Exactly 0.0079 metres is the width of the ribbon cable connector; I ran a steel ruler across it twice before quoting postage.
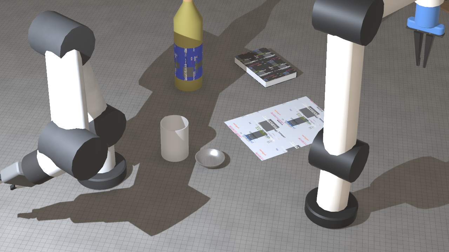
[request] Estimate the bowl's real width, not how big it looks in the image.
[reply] around 0.08 metres
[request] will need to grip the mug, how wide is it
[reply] around 0.07 metres
